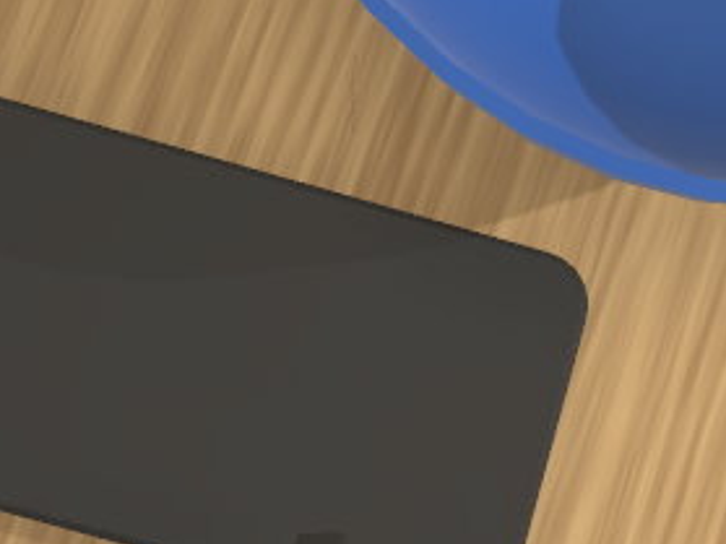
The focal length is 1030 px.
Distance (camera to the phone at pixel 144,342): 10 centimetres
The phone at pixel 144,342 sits 10 centimetres from the camera.
